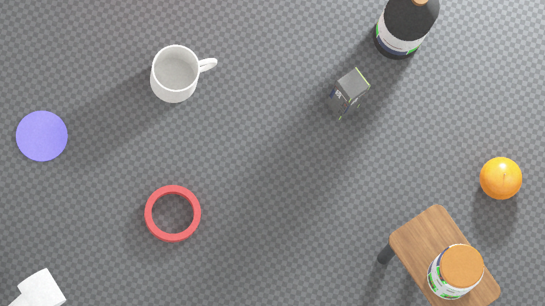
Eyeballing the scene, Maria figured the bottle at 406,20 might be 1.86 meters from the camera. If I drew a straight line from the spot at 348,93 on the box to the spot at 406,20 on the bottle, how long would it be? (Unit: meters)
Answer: 0.16
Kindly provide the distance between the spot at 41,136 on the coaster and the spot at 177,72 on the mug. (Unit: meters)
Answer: 0.27
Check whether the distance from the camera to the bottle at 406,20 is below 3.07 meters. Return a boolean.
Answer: false
